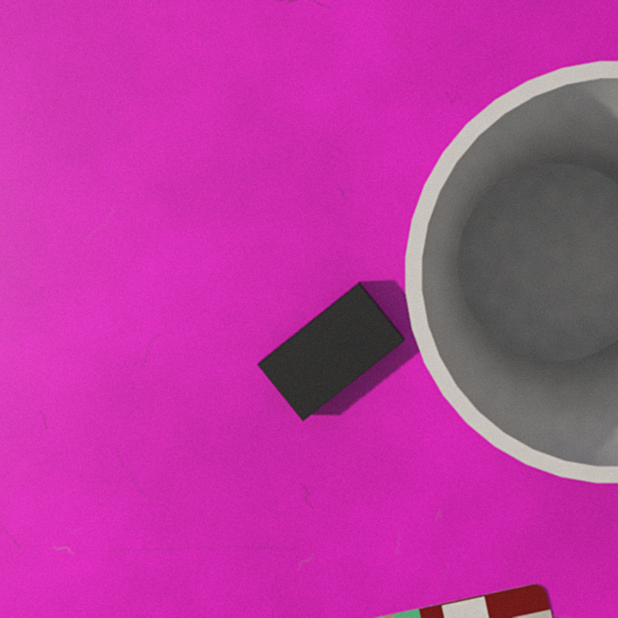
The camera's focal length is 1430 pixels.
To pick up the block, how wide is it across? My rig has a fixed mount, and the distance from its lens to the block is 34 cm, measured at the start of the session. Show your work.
Depth ≈ 34.0 cm (your figure)
Edge pixels: (308, 323), (353, 380)
Apparent span = √((353 - 308)² + (380 - 323)²) = 73 px
Real span = depth · apparent span / focal length = 34.0 · 73 / 1430 = 1.7 cm
